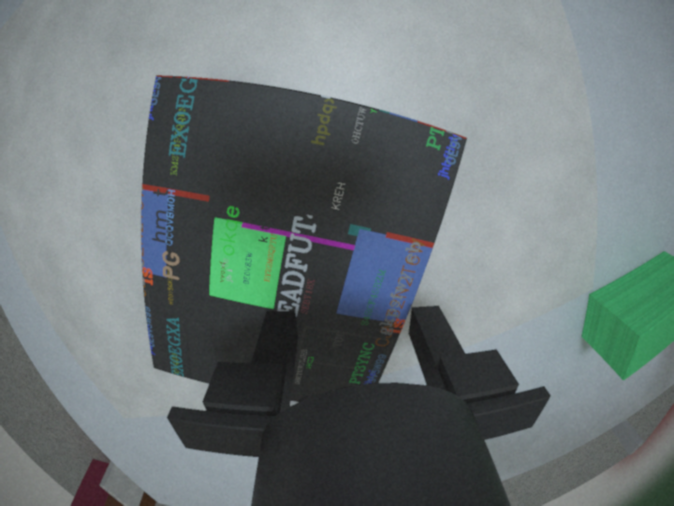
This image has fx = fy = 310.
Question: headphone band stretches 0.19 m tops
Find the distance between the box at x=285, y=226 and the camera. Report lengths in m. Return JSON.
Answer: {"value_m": 0.128}

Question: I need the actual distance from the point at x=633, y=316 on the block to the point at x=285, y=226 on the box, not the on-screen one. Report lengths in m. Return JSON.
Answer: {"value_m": 0.248}

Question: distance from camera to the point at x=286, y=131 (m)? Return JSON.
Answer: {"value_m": 0.113}

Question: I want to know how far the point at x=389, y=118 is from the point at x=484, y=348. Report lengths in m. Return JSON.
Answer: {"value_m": 0.176}

